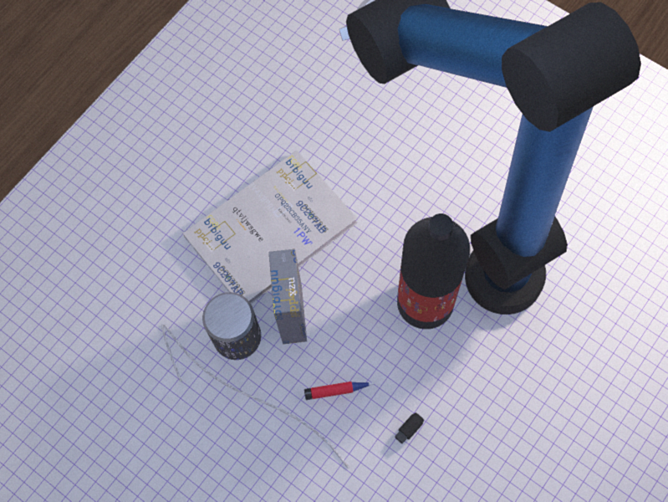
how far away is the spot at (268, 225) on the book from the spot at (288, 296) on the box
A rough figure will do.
0.2 metres
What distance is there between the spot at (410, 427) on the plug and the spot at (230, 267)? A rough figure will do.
0.4 metres
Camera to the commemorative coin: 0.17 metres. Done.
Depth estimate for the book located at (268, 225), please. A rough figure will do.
1.5 metres
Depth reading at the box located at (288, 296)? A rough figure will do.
1.3 metres
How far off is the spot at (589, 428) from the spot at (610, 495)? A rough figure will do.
0.1 metres
